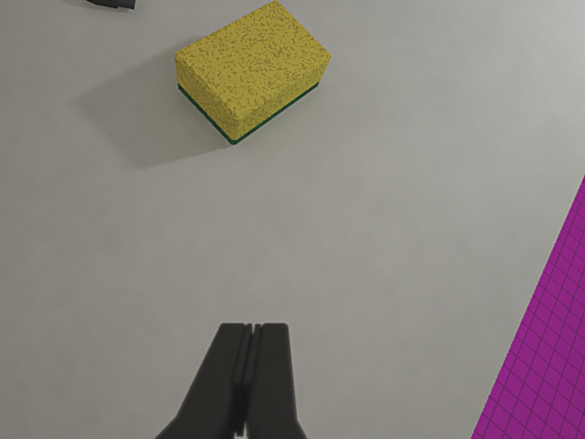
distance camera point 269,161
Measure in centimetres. 24.4 centimetres.
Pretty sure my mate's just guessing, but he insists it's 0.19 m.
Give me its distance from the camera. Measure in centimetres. Point 269,161 sits about 24.4 centimetres away.
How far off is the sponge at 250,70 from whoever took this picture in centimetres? About 22.2 centimetres.
